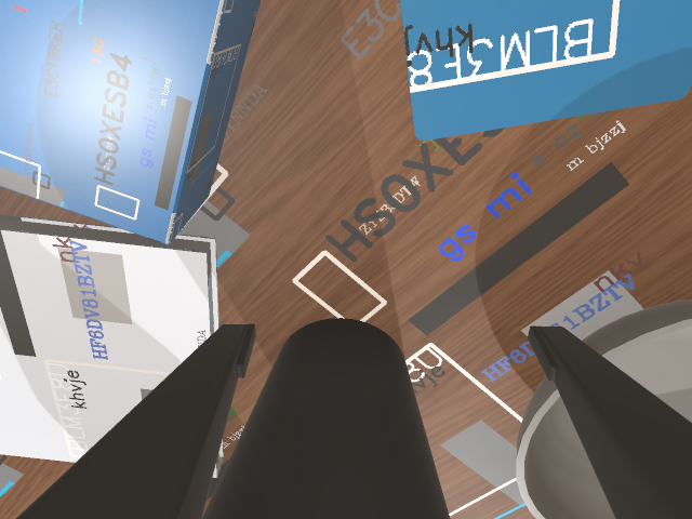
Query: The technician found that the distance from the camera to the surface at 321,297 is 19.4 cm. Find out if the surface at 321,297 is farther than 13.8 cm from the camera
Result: Yes.
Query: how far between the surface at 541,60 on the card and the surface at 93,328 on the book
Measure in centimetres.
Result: Around 19.1 cm.
